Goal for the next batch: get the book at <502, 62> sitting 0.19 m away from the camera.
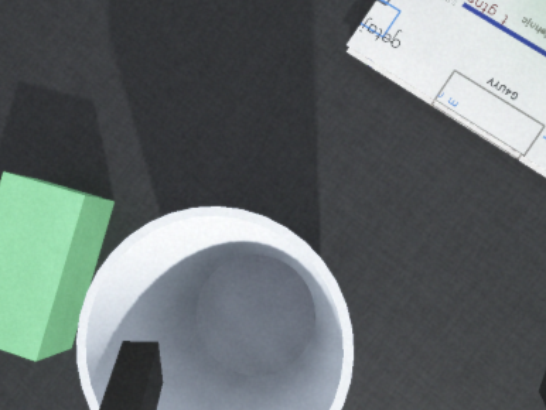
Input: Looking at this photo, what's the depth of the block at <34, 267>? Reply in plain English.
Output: 0.253 m or so.
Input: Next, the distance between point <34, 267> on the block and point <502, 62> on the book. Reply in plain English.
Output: That's roughly 0.219 m.
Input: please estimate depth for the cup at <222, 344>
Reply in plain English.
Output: About 0.27 m from the camera.
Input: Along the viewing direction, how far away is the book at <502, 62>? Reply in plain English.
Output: Close to 0.257 m.
